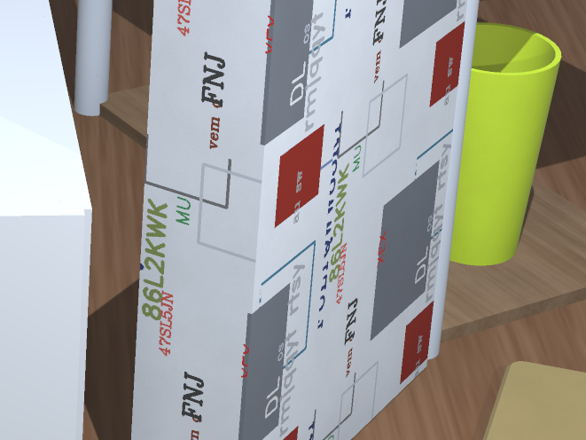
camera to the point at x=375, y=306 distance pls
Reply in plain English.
The range from the camera to the point at x=375, y=306 is 113.8 cm.

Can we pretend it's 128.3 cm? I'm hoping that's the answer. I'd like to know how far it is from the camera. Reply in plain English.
Measured from the camera, the point at x=375, y=306 is 113.8 cm away.

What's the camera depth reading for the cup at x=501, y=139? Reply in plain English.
The range from the camera to the cup at x=501, y=139 is 126.6 cm.

